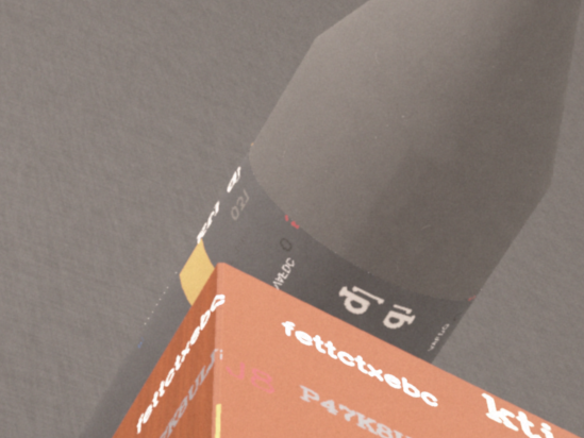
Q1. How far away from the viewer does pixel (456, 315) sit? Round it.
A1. 52 centimeters from the camera.

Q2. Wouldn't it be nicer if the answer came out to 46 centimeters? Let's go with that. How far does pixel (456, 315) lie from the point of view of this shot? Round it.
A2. Depth: 52 centimeters.

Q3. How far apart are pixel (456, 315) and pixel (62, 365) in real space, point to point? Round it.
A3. About 21 centimeters apart.

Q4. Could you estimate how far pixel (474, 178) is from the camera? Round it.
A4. That's 49 centimeters.

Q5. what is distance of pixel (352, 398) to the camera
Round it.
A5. Estimated at 27 centimeters.

